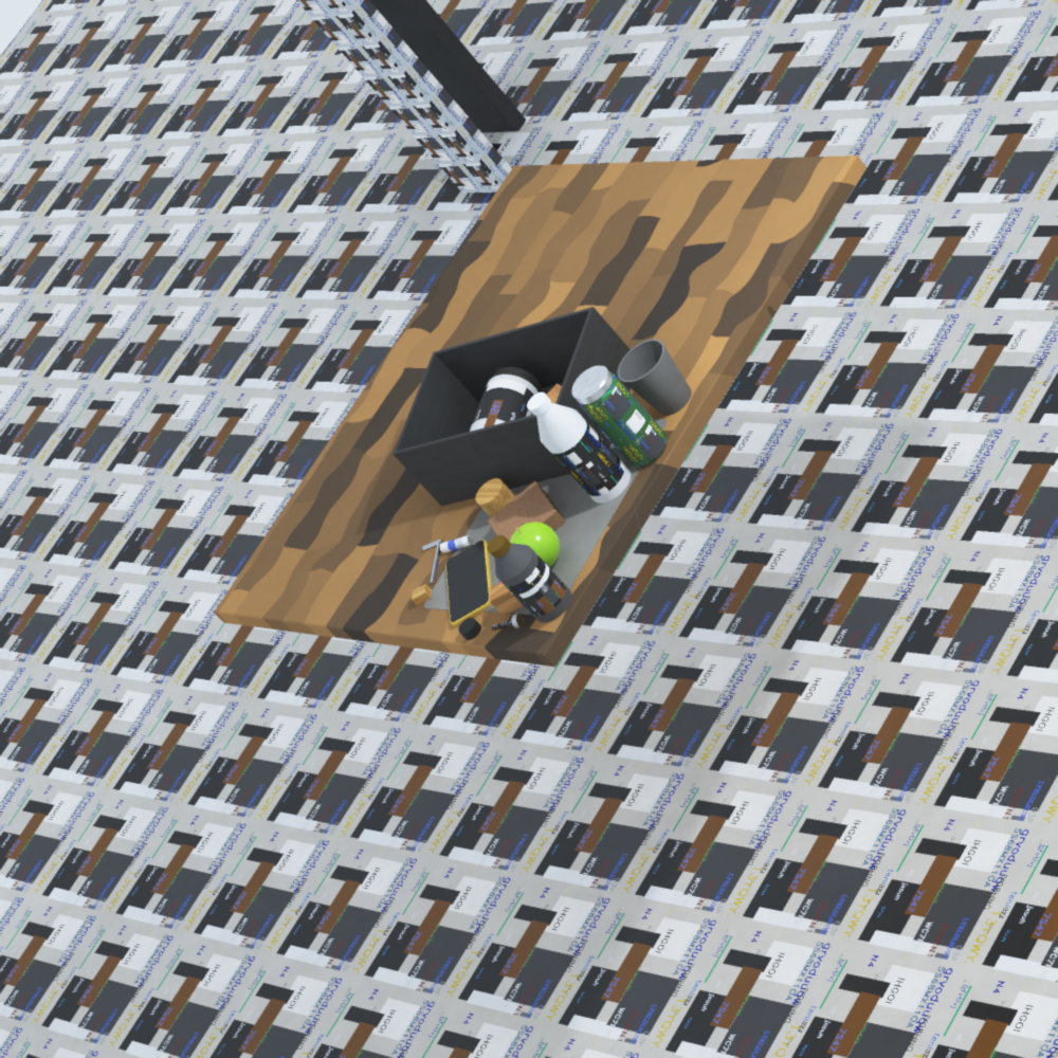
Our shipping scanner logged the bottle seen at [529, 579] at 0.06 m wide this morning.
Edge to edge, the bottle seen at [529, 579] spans 0.06 m.
